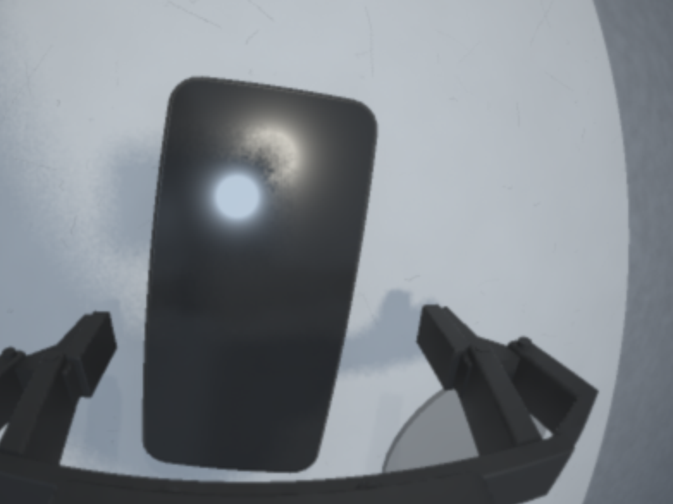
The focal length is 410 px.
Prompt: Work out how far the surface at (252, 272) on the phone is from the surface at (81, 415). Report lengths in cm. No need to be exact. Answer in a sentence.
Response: Taking depth into account, the surface at (252, 272) on the phone and the surface at (81, 415) are 10 cm apart.

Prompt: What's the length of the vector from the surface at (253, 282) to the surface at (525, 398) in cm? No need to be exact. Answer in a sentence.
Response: The straight-line distance between the surface at (253, 282) and the surface at (525, 398) is 10 cm.

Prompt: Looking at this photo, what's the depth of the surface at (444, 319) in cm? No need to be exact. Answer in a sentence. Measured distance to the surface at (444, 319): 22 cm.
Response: The distance between the lens and the surface at (444, 319) is 22 cm.

